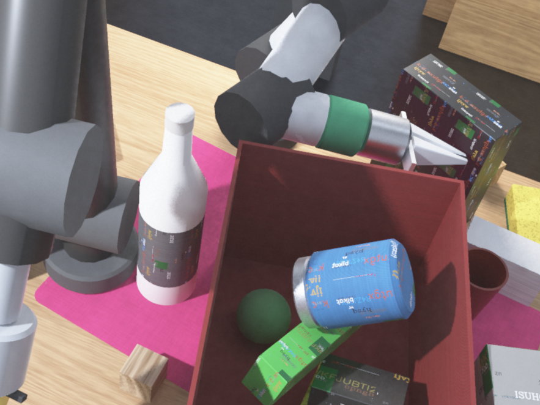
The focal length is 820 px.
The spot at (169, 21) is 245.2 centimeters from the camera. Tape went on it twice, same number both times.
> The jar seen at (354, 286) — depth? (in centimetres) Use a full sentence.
The depth of the jar seen at (354, 286) is 73 centimeters.
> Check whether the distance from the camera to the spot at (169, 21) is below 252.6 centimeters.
yes
